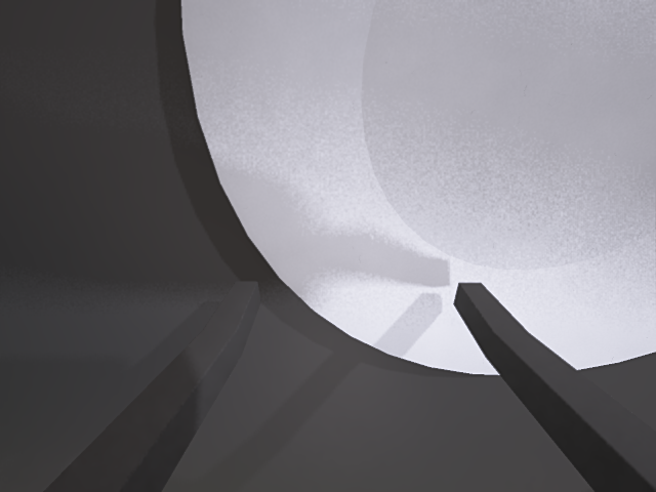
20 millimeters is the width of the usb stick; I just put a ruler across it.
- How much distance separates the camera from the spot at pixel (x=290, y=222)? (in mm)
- 111 millimeters from the camera.
